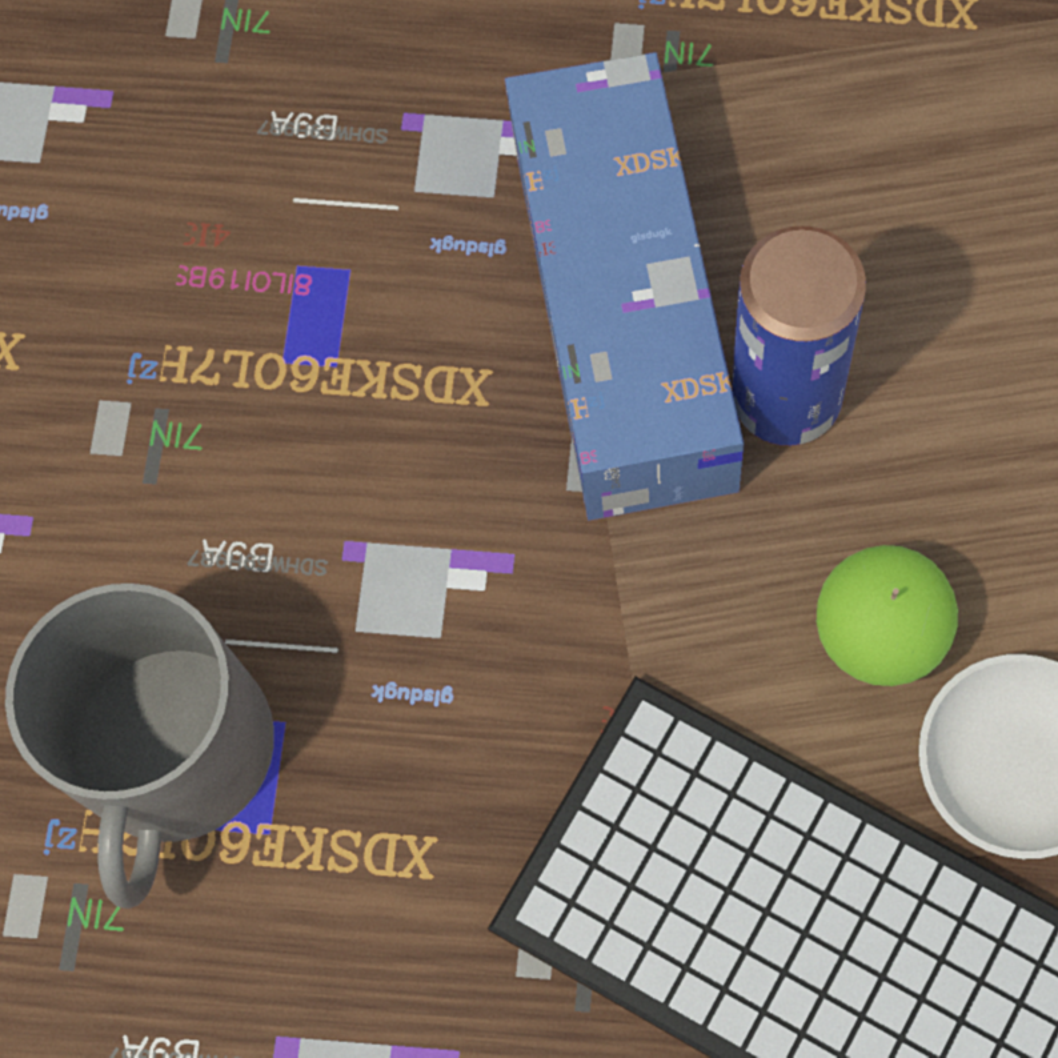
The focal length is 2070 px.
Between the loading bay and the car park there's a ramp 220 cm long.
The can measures 5.1 cm across.
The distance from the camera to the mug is 93.8 cm.
